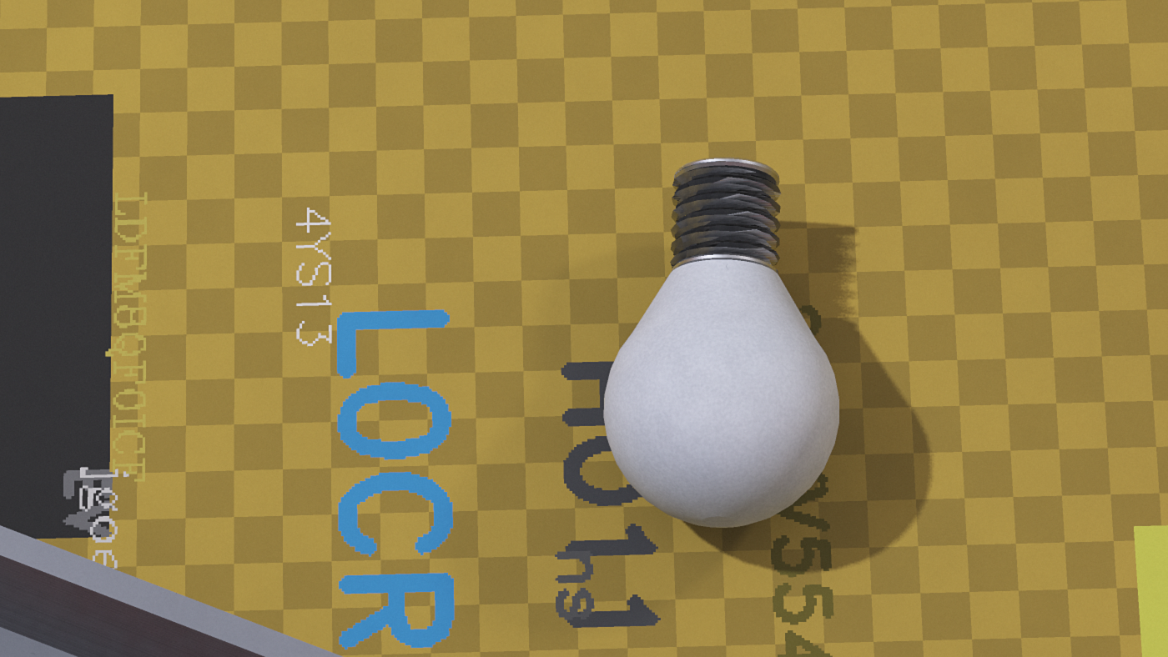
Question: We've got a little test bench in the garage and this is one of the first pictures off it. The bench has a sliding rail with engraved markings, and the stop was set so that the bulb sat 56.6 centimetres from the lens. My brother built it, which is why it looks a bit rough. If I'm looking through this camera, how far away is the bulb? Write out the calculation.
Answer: Depth = 56.6 cm (as stated)
No estimate is needed, so the answer is 56.6 cm.
